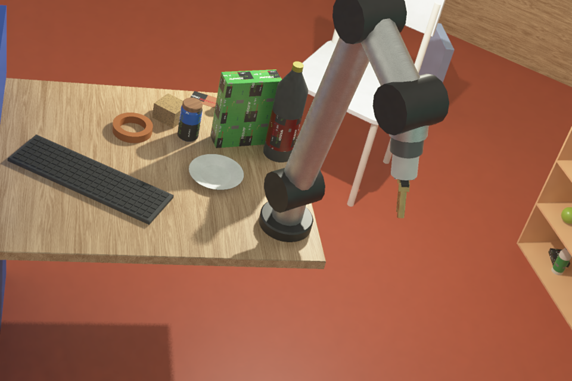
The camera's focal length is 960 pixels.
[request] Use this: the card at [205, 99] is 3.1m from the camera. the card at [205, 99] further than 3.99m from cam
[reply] no
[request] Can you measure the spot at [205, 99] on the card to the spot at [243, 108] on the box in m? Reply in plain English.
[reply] The straight-line distance between the spot at [205, 99] on the card and the spot at [243, 108] on the box is 0.29m.
